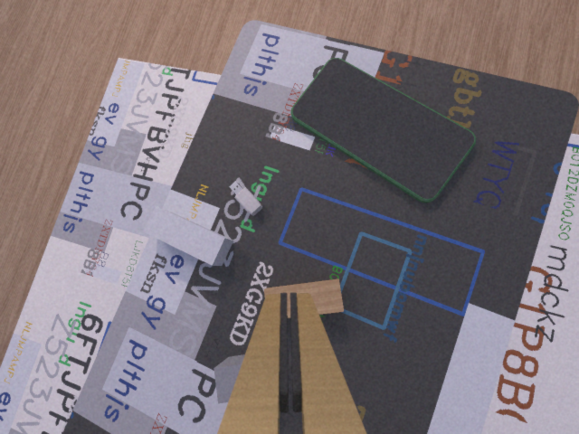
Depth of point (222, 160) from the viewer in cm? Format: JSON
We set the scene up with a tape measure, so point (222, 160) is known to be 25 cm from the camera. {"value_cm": 25}
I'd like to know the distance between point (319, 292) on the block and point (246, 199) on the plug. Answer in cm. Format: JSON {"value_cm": 8.6}
